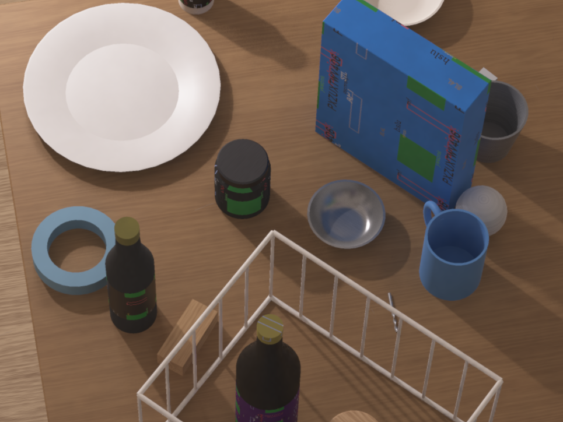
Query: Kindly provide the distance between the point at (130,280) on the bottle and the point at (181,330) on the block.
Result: About 0.13 m.
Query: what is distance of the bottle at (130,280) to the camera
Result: About 2.82 m.
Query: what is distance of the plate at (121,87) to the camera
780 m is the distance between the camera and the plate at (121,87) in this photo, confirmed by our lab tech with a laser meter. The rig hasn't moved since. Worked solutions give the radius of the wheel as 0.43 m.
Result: About 3.12 m, going by the photo. Is 780 m a typo?
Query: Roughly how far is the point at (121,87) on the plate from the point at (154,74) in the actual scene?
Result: About 0.05 m.
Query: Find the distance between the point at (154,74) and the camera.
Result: About 3.13 m.
